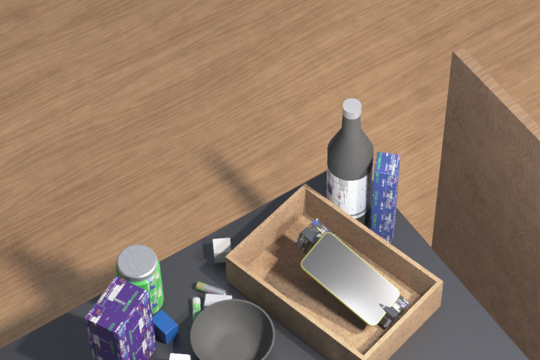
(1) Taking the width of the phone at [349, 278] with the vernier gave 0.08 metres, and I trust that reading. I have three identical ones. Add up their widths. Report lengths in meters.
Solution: 0.24 metres
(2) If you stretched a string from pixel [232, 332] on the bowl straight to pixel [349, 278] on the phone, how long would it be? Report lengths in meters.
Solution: 0.22 metres
